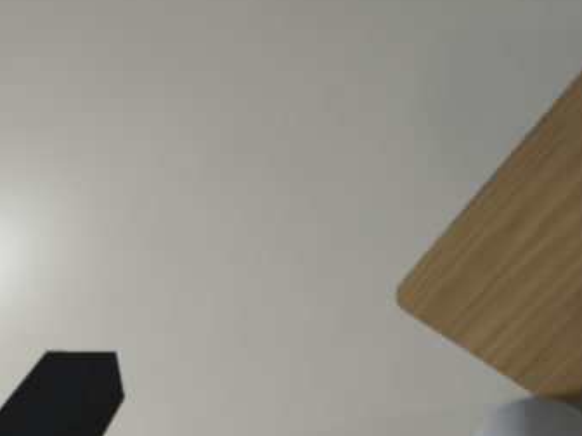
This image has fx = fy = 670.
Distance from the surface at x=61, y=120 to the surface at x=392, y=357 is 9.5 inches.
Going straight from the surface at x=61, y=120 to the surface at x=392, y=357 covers 9.5 inches.
